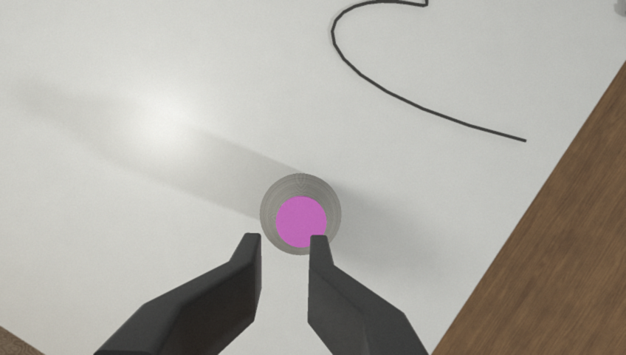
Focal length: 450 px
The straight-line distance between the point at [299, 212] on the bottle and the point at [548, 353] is 110.9cm.
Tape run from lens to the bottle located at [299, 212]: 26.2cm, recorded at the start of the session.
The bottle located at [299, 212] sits 26.2cm from the camera.
